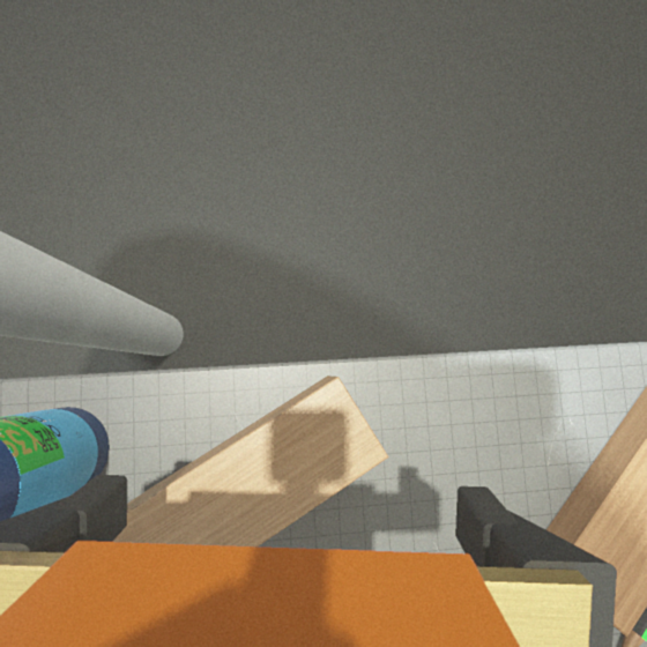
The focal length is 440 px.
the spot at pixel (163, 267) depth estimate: 94.7 cm.
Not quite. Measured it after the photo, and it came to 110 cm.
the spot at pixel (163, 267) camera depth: 110 cm.
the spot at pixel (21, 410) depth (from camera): 26.7 cm.
